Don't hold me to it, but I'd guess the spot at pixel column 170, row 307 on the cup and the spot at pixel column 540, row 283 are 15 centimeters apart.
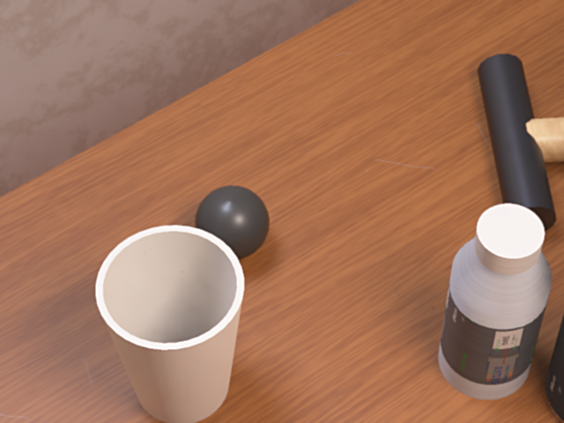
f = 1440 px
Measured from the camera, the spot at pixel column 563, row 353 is 68 centimeters away.
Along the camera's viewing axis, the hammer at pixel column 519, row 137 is 79.2 centimeters out.
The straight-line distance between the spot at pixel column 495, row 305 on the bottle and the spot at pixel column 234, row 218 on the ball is 15.5 centimeters.
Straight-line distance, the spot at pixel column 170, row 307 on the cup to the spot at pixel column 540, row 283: 18.4 centimeters.
